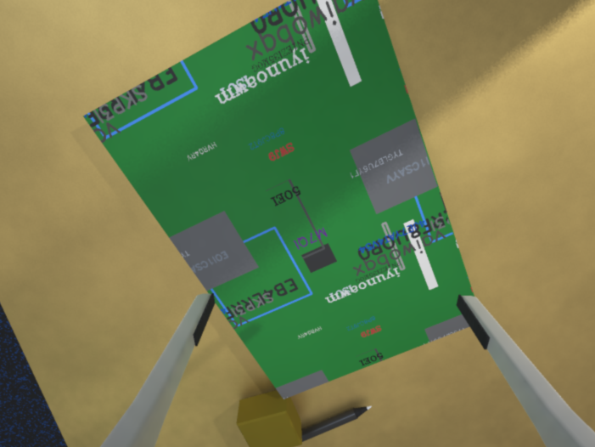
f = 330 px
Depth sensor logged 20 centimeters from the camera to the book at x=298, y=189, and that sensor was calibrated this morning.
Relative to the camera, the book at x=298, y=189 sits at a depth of 20 centimeters.
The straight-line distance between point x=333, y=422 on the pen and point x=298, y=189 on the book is 21.7 centimeters.
